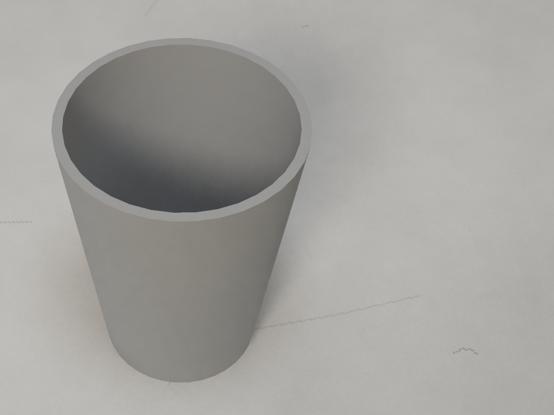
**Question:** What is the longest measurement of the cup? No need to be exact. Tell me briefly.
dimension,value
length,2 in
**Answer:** I'll go with the given 2 in.

